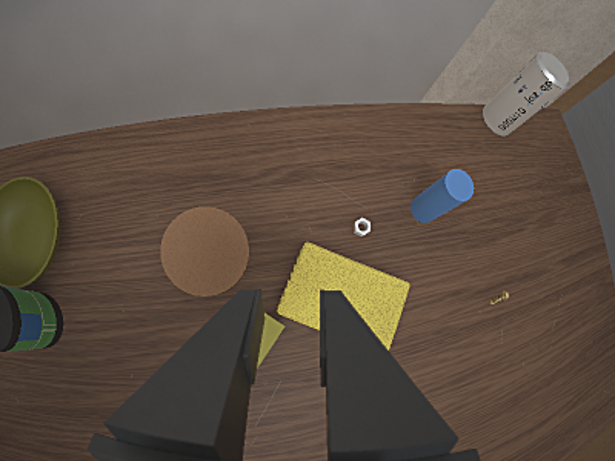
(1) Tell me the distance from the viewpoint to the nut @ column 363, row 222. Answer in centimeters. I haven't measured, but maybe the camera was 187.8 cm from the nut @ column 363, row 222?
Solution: 35.3cm
